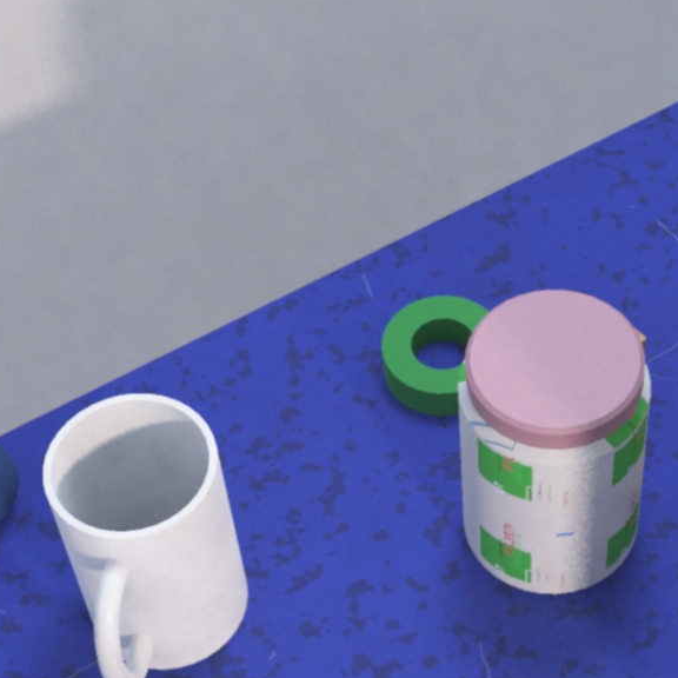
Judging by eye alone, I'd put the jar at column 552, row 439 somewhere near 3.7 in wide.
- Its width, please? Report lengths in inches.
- I'd put it at 3.1 in.
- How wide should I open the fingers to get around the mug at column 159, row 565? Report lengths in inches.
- Just about 2.7 in.
